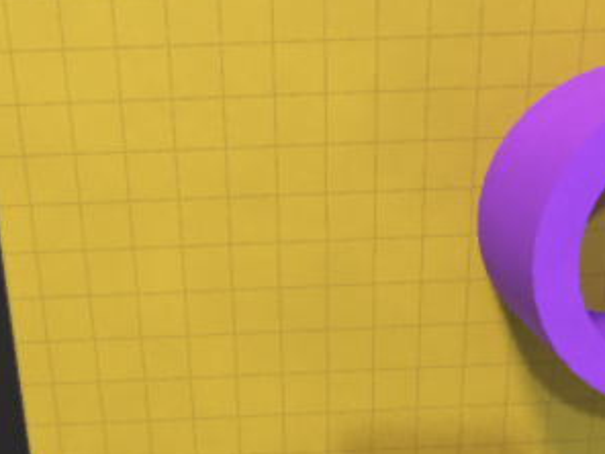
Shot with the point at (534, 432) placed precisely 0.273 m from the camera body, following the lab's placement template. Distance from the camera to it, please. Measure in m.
The depth is 0.273 m.
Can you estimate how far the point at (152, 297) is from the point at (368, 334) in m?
It comes to 0.079 m.
